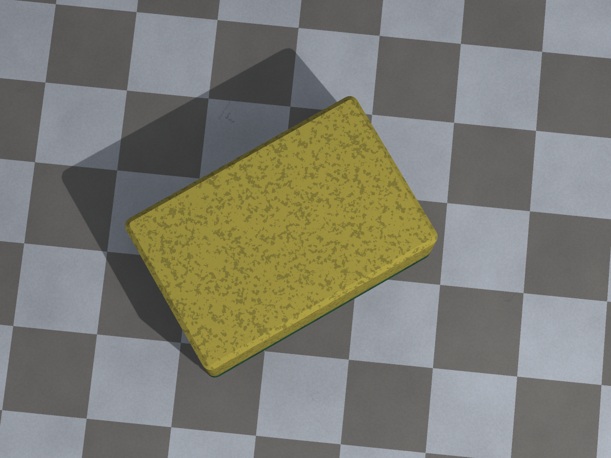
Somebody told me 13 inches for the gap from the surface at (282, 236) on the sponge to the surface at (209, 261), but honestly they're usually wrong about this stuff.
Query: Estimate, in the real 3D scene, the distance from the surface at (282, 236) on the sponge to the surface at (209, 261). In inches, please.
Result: 1.2 inches
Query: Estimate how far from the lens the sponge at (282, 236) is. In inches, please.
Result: 24.6 inches
